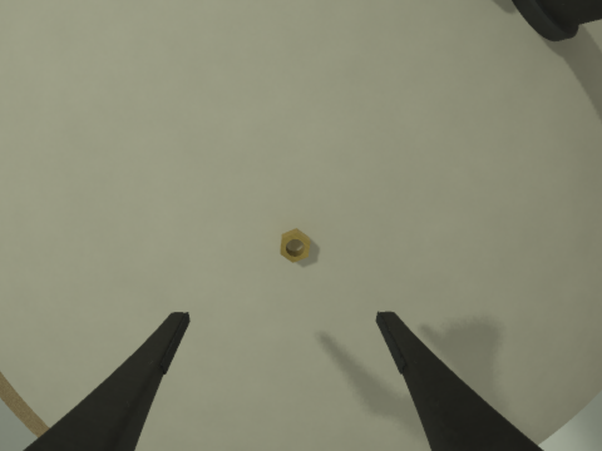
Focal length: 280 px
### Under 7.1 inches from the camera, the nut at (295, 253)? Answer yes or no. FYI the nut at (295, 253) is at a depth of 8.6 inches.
no

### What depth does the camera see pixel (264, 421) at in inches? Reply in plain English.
Pixel (264, 421) sits 11.3 inches from the camera.

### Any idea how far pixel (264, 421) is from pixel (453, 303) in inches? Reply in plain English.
The straight-line distance between pixel (264, 421) and pixel (453, 303) is 10.2 inches.

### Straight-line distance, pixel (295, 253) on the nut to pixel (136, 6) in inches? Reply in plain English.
Going straight from pixel (295, 253) on the nut to pixel (136, 6) covers 10 inches.

